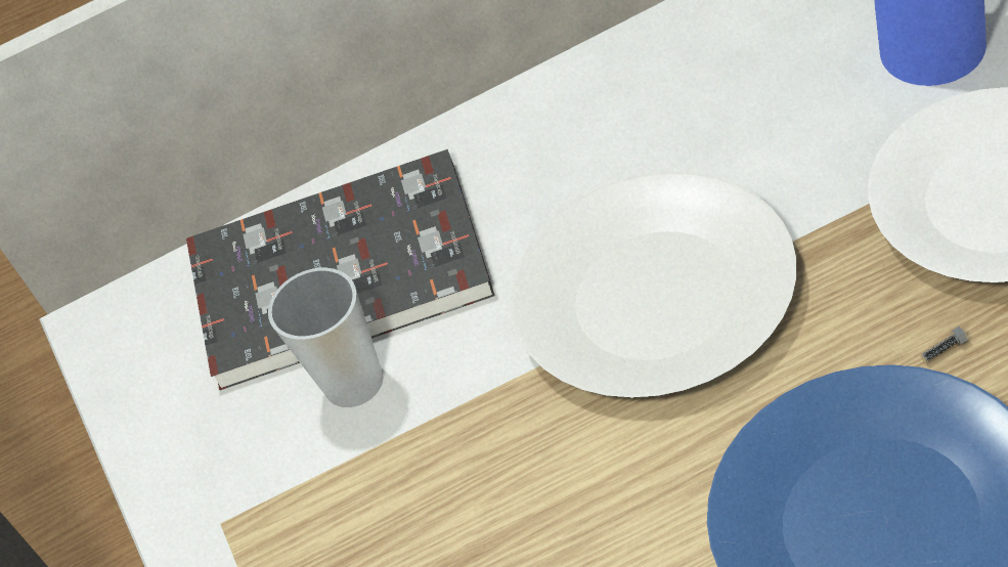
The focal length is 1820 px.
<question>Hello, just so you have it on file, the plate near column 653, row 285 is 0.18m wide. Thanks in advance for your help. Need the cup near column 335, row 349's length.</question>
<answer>0.09m</answer>
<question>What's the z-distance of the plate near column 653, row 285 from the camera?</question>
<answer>1.15m</answer>
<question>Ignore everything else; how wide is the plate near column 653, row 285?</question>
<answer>0.18m</answer>
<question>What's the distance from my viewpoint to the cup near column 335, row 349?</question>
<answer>1.08m</answer>
